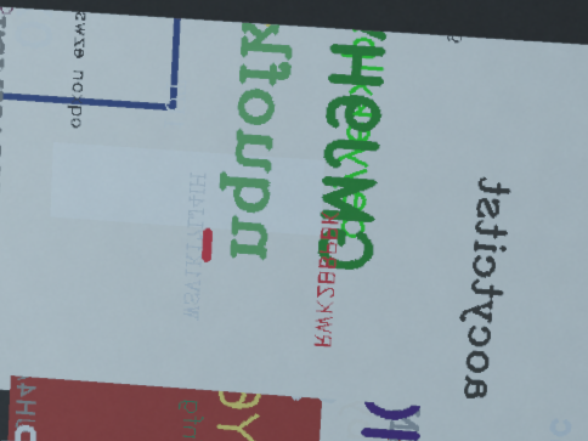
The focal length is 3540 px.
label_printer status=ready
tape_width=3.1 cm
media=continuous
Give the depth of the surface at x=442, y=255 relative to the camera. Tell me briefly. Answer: I'd say 58.5 cm.
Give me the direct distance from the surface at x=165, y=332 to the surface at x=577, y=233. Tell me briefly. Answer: I get 7 cm.
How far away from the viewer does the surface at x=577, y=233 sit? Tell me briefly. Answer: The surface at x=577, y=233 sits about 58.3 cm away.
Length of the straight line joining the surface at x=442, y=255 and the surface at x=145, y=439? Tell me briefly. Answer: I get 5.9 cm.
